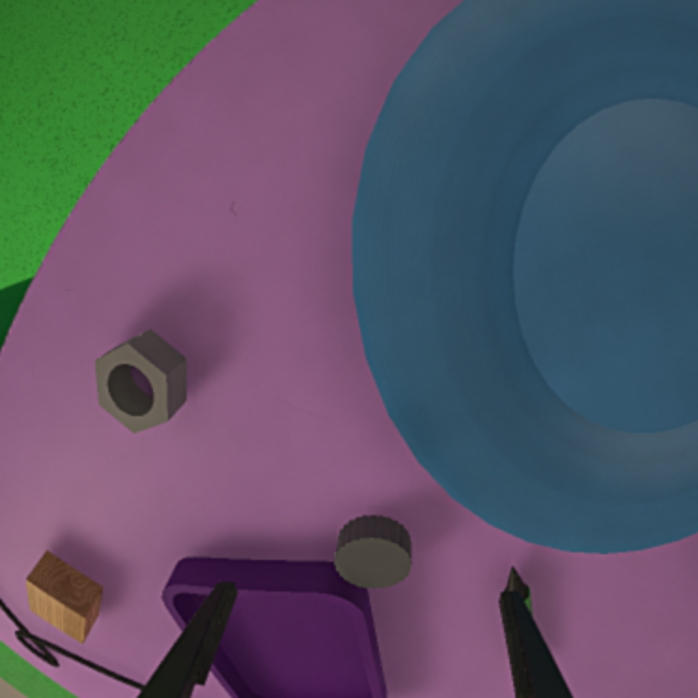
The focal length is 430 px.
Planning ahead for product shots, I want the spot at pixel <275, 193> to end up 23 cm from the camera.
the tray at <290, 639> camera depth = 17 cm
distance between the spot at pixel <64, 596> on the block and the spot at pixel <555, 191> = 26 cm
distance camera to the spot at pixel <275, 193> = 11 cm
